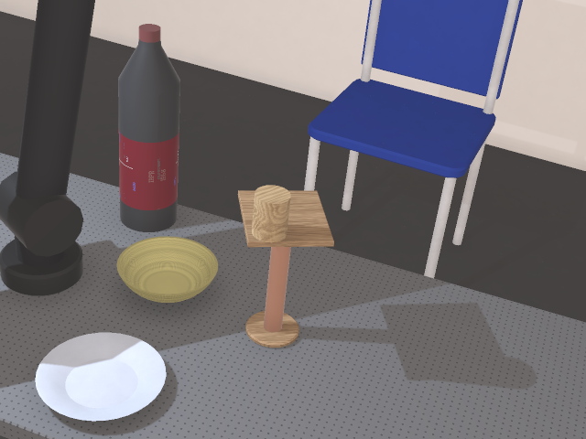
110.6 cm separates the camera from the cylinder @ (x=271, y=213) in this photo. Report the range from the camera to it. The depth is 110.6 cm.
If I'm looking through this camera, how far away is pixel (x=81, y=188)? The depth is 158.3 cm.
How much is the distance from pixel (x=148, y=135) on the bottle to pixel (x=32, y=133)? It comes to 21.7 cm.
